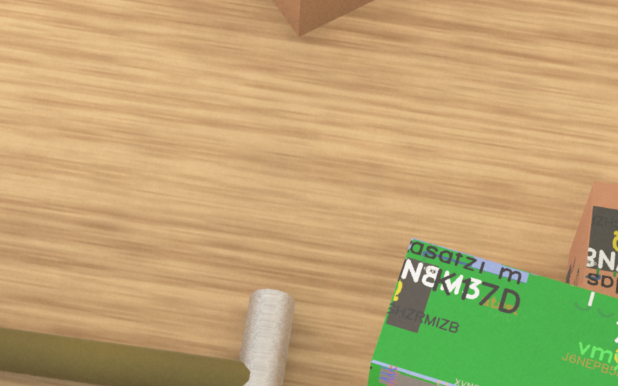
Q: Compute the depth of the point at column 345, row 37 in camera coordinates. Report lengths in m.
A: 1.129
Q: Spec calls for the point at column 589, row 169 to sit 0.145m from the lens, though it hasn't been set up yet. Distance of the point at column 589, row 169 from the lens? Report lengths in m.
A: 1.087
